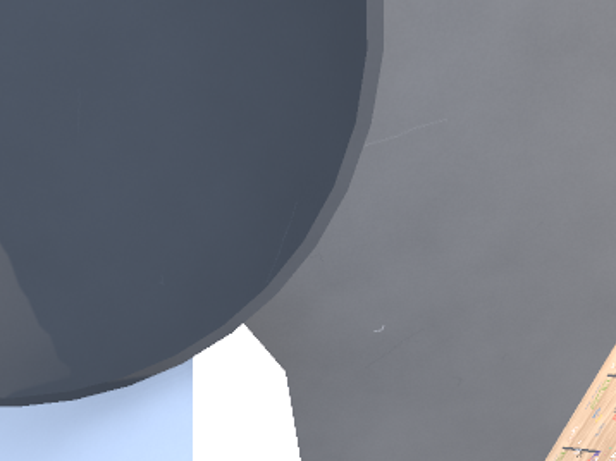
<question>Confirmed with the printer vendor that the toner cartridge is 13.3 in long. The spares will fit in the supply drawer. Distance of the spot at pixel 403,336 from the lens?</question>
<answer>About 8.5 in.</answer>
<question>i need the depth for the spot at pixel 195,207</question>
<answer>About 6.5 in.</answer>
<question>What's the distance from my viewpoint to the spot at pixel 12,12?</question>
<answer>About 5.8 in.</answer>
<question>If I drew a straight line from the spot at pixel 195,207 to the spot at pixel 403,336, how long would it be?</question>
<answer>About 3.4 in.</answer>
